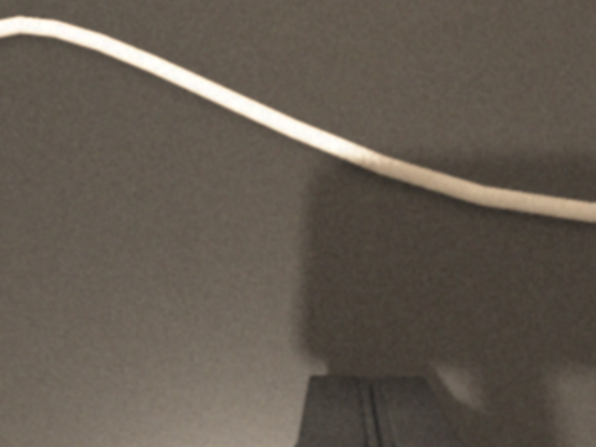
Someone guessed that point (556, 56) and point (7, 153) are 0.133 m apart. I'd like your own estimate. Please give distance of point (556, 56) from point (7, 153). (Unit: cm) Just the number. 15.8
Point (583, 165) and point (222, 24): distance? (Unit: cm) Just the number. 11.2
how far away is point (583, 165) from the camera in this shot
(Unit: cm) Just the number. 14.9
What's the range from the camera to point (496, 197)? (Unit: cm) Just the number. 14.3
